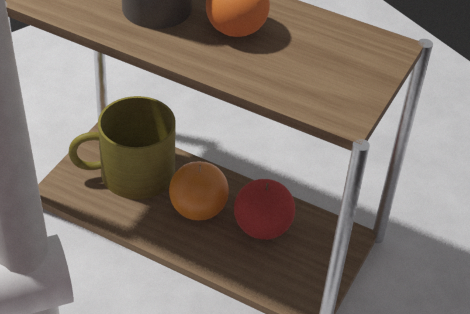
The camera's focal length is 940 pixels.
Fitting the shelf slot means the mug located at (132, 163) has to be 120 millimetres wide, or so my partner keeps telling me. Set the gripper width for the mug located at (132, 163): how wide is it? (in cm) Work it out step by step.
Depth ≈ 110.6 cm
Edge pixels: (98, 118), (174, 173)
Span in the image = √((174 − 98)² + (173 − 118)²) = 94 px
True span = depth × span in the image / focal length = 110.6 × 94 / 940 = 11.1 cm
